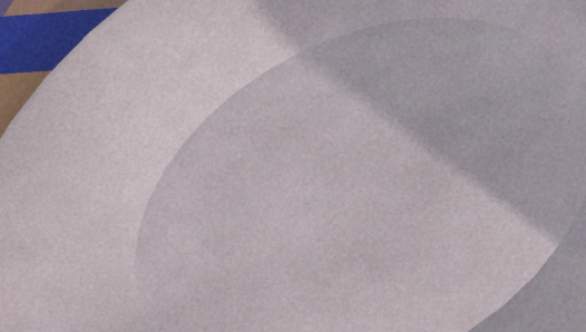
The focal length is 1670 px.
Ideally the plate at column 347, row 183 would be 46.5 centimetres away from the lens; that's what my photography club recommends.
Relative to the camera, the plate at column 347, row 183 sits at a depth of 38.1 centimetres.
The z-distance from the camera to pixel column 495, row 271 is 34.5 centimetres.
